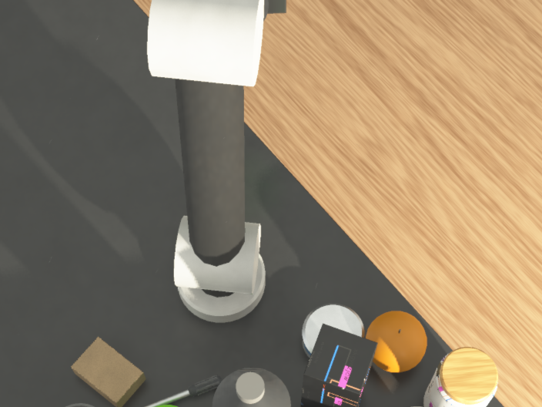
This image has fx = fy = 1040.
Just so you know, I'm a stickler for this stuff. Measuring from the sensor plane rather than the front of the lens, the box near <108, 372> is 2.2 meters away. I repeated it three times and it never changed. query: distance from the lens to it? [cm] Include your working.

Depth = 220.0 cm, as given
Answer: 220.0 cm
